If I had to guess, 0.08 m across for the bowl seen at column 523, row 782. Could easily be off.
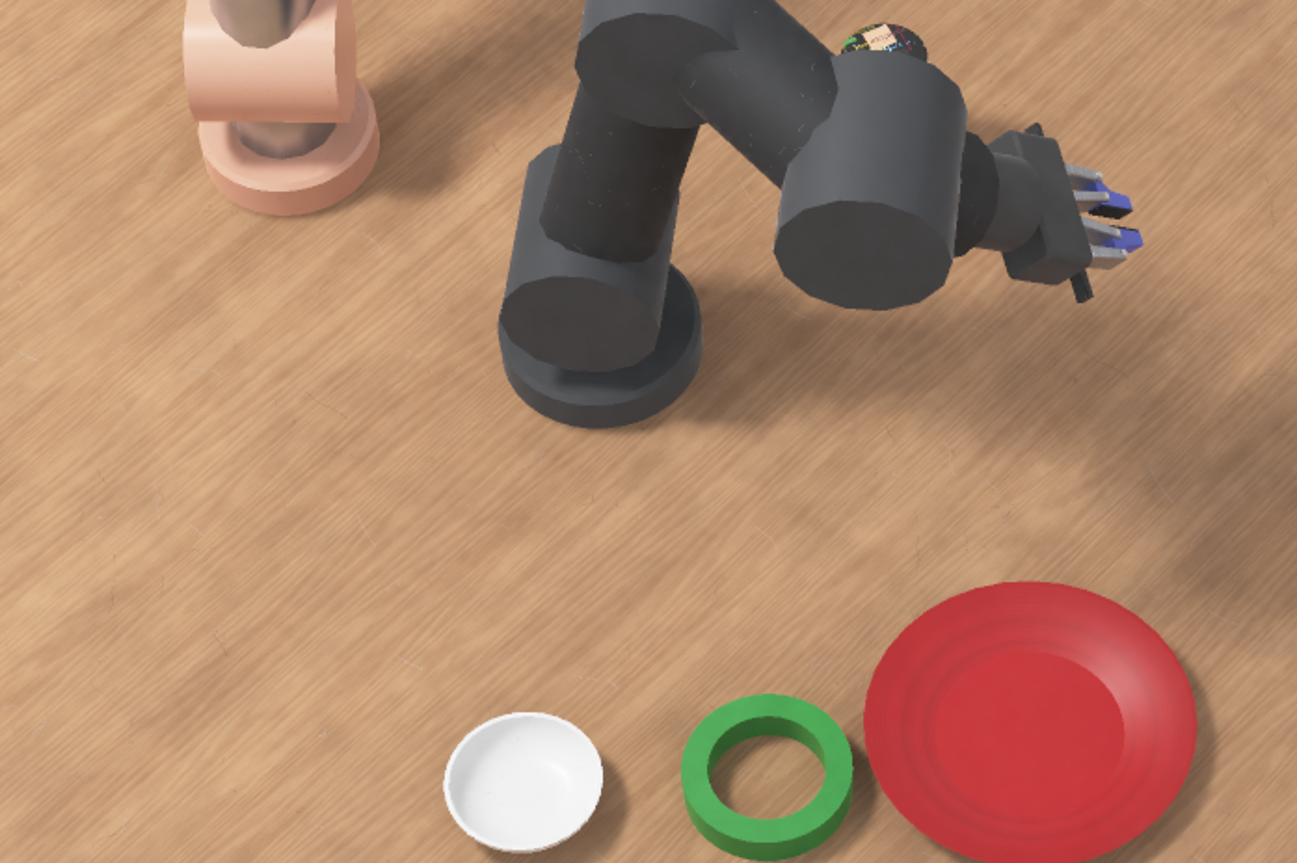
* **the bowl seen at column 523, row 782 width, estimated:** 0.1 m
